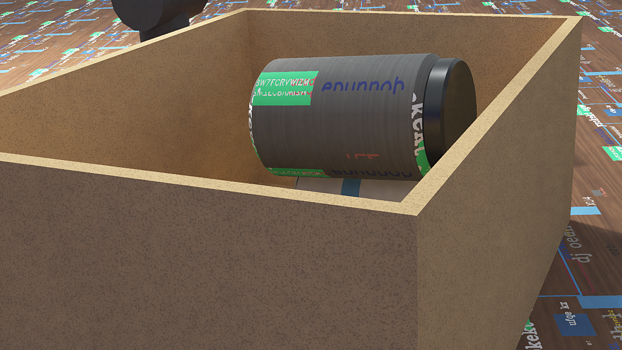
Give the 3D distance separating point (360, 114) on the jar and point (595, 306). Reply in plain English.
It's about 205 mm.
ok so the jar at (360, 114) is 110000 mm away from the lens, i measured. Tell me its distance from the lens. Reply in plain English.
Roughly 548 mm. The 110000 mm figure must have the wrong number or unit.
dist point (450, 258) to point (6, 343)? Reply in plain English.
About 235 mm.
